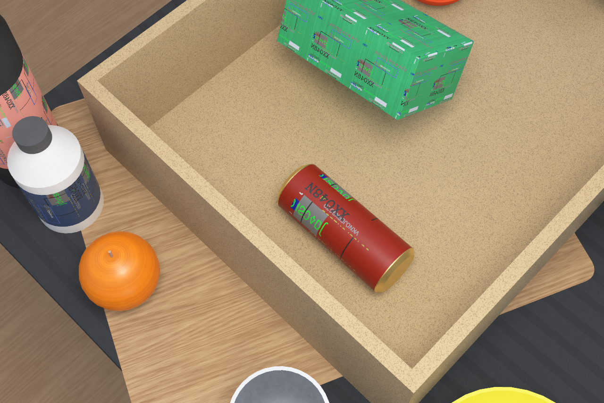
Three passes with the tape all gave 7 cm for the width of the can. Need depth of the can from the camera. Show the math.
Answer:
Actual size ≈ 7.0 cm, as given
Endpoints: (326, 248), (362, 205)
Apparent size = √((362 − 326)² + (248 − 205)²) = 56 px
Focal length ≈ 800 px
Distance = focal length × actual size / apparent size = 800 × 7.0 / 56 = 100.0 cm
